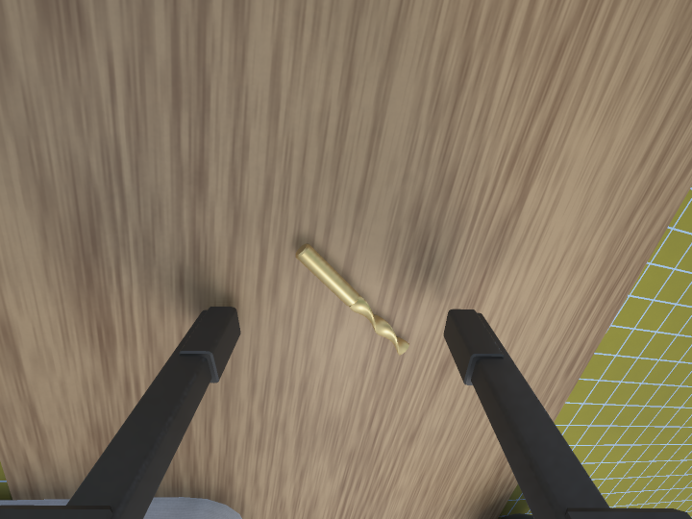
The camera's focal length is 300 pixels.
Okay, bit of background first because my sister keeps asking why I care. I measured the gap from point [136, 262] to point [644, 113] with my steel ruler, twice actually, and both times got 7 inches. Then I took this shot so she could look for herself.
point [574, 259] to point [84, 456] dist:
8.3 inches.
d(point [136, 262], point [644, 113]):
7 inches.
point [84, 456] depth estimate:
4.6 inches.
